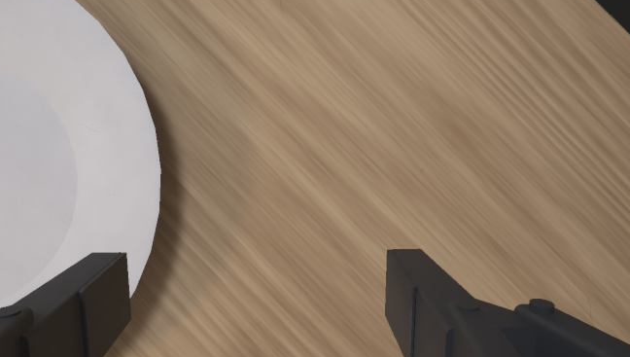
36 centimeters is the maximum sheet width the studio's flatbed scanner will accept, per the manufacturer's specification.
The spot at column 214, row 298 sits 22.6 centimeters from the camera.
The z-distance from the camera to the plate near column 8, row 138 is 22.5 centimeters.
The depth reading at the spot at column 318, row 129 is 22.9 centimeters.
